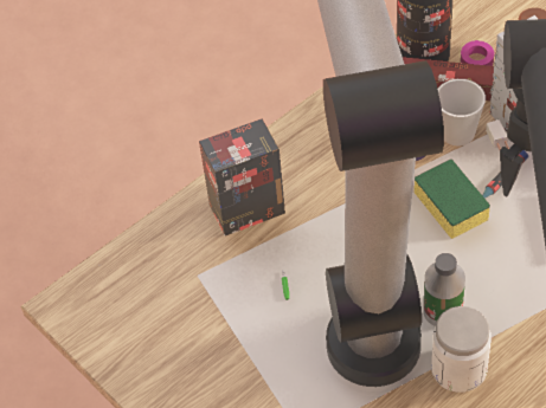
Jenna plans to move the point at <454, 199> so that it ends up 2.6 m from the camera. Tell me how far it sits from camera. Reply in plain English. Measured from the camera, the point at <454, 199> is 2.17 m away.
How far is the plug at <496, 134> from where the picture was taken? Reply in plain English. The range from the camera to the plug at <496, 134> is 2.26 m.
